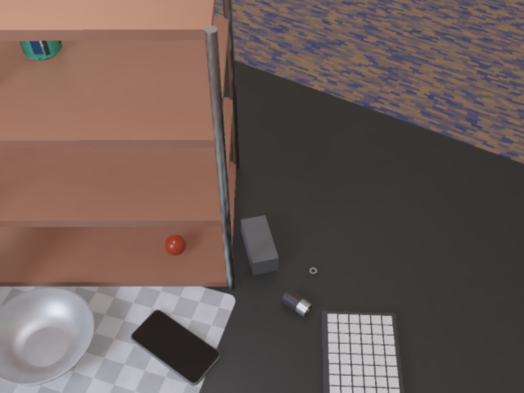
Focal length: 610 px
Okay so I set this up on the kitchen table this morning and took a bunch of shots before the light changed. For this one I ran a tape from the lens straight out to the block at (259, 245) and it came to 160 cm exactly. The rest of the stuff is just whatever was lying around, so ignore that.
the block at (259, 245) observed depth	160 cm
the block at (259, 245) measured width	7.3 cm
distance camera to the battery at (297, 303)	150.6 cm
